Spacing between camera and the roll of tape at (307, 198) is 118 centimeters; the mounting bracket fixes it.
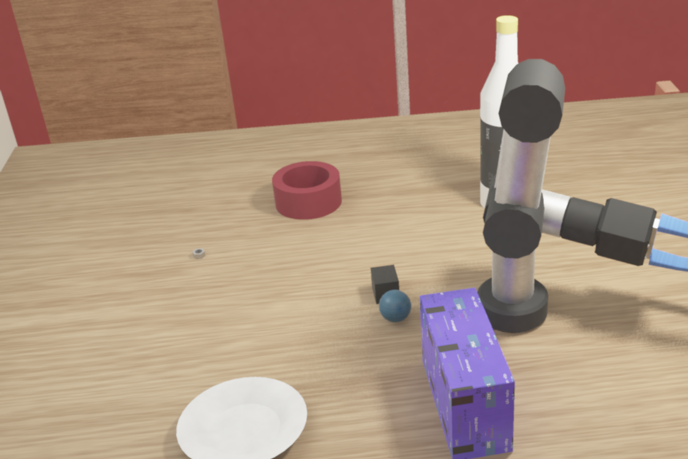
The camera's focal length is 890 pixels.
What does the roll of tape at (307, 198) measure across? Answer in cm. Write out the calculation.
Distance = 118.0 cm (given)
Edge pixels: (273, 193), (340, 187)
Size in pixels = sqrt((340 - 273)^2 + (193 - 187)^2) = 67 px
Actual size = distance * size in pixels / focal length = 118.0 * 67 / 890 = 8.9 cm
